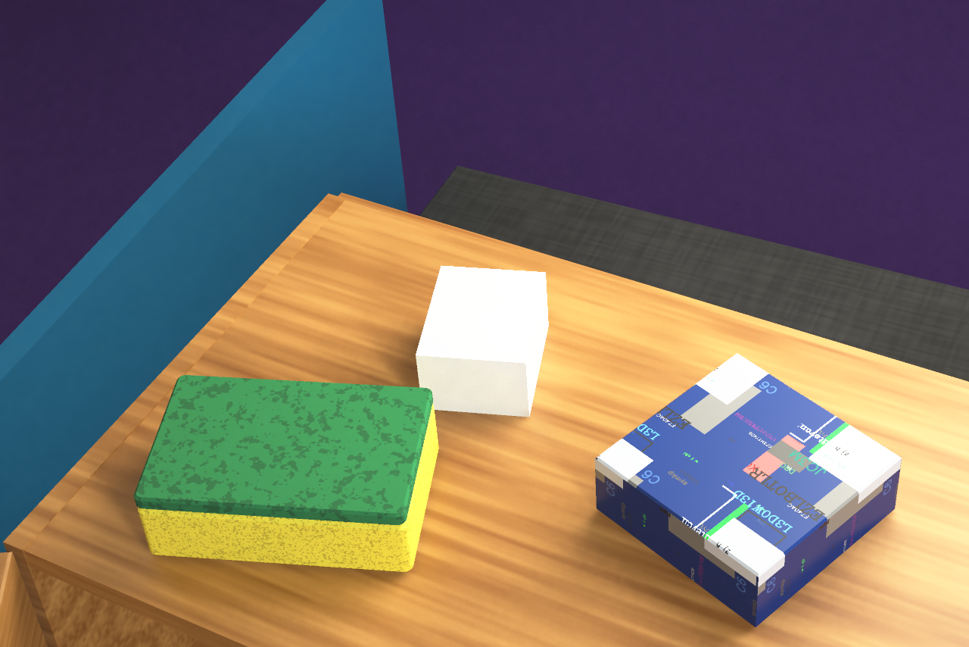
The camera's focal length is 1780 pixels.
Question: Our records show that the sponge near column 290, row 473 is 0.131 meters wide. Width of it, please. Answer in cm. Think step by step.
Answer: Physical size ≈ 13.1 cm (your figure)
Answer: 13.1 cm
